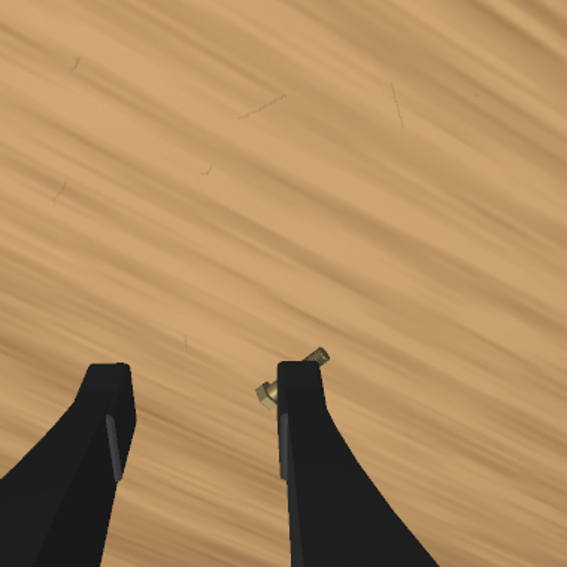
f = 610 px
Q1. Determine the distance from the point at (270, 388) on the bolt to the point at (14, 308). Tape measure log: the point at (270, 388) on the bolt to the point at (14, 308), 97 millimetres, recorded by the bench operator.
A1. 97 millimetres

